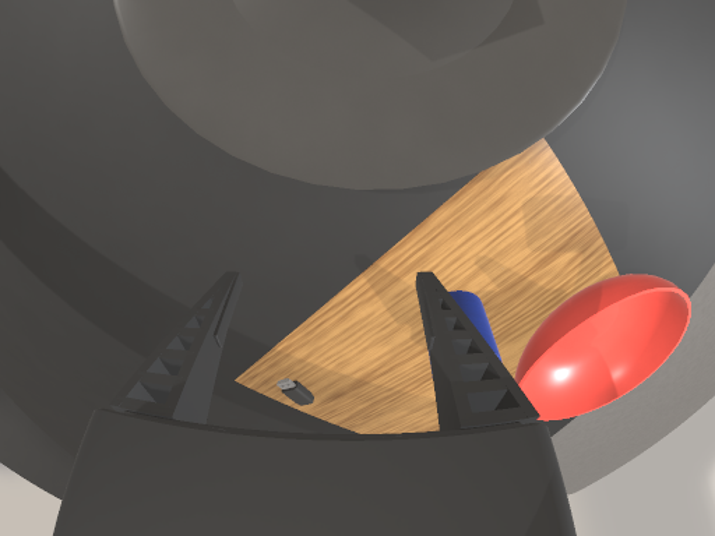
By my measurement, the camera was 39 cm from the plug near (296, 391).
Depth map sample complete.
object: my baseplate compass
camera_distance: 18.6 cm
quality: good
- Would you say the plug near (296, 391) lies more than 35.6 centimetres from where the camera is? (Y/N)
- Y
